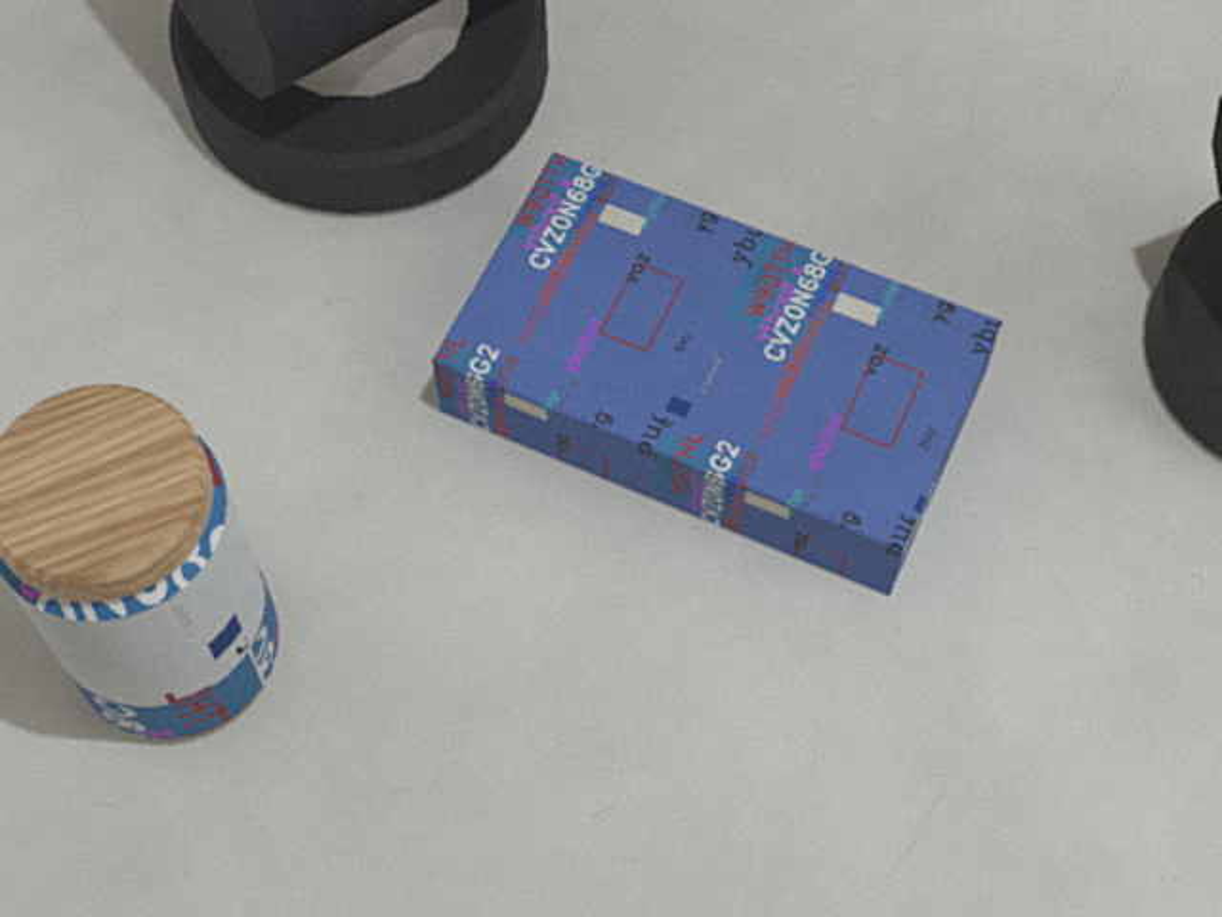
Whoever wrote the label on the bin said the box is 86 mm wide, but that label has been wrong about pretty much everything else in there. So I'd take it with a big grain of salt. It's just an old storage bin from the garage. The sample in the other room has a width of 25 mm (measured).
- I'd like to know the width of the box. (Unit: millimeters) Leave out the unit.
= 98
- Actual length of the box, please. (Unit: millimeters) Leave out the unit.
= 168
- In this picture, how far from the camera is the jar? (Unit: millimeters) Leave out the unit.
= 523
